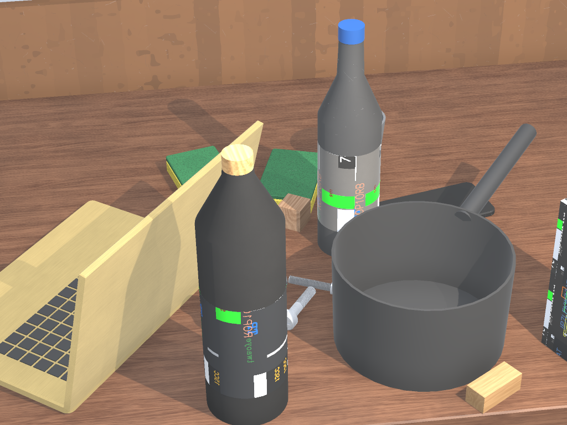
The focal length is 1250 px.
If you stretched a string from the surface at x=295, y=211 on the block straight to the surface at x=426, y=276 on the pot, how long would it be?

~0.19 meters

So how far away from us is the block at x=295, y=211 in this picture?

~1.58 meters

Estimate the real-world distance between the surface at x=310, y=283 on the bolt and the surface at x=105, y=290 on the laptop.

~0.32 meters

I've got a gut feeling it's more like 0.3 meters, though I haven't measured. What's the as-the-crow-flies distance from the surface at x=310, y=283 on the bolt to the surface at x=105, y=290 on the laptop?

~0.32 meters

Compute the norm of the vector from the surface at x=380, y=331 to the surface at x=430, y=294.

~0.18 meters

